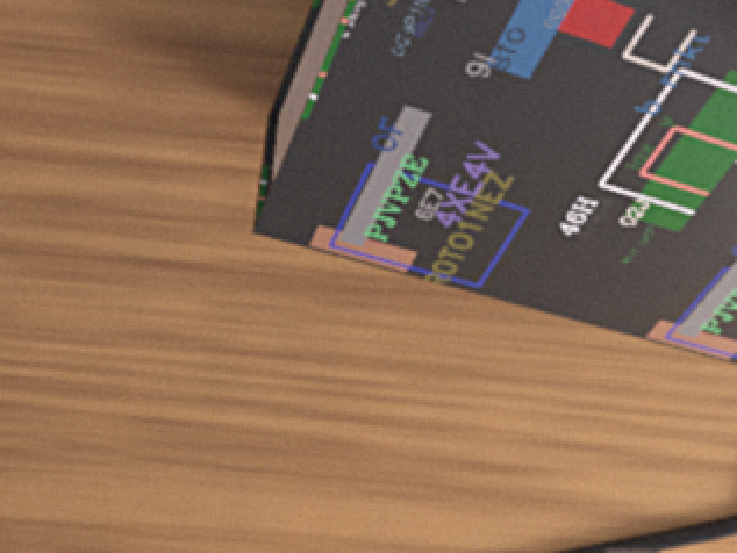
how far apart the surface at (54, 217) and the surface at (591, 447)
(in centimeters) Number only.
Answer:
15.8
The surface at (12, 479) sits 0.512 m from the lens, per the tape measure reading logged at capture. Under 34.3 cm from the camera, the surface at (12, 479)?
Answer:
No
